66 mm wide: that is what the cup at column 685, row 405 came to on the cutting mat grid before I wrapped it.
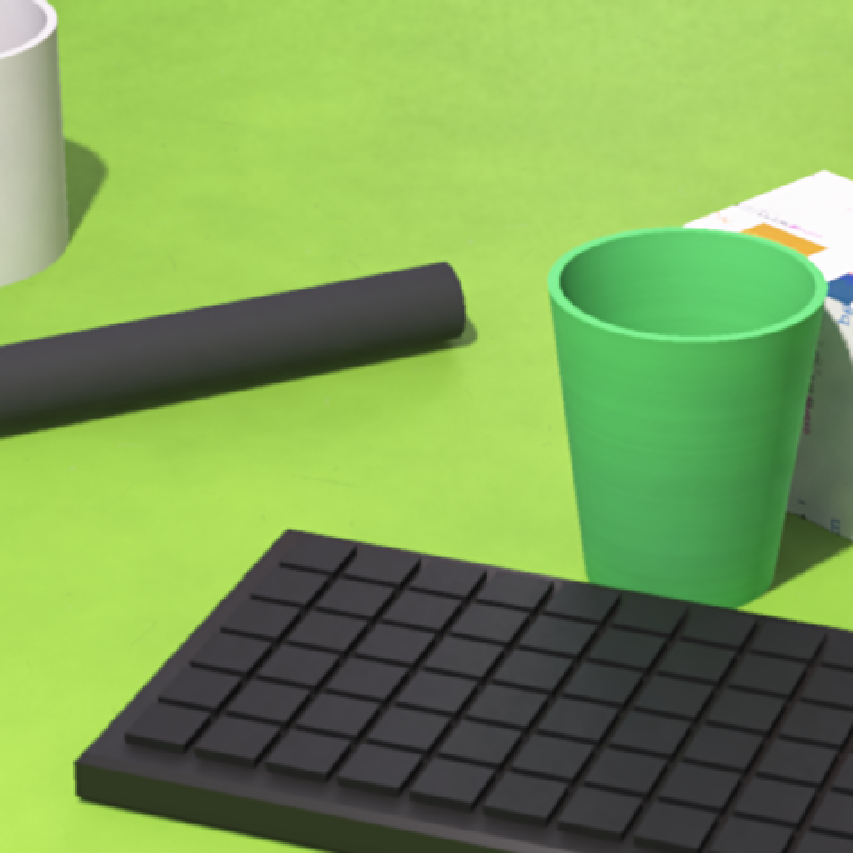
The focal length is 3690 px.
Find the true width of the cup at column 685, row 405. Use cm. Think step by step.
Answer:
Physical span = 6.6 cm (given)
There's nothing to calculate: the width is 6.6 cm.
